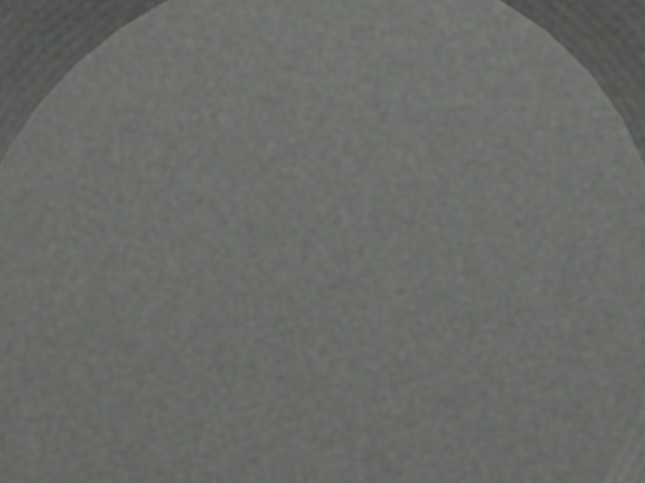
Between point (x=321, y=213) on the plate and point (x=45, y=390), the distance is 38 mm.
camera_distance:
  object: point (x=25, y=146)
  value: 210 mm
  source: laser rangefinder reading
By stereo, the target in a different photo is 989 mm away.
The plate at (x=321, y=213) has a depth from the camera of 199 mm.
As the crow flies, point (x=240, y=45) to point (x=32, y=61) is 26 mm.
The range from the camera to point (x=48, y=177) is 208 mm.
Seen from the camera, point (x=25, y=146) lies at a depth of 210 mm.
